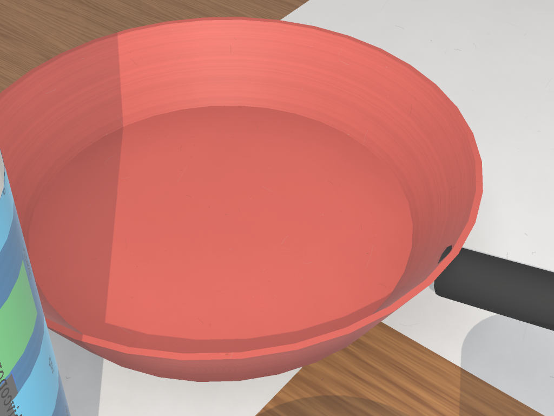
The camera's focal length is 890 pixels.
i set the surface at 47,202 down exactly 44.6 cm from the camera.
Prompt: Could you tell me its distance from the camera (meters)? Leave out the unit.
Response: 0.446

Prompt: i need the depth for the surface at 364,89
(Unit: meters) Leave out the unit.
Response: 0.479

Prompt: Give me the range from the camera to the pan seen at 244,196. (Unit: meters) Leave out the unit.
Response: 0.449

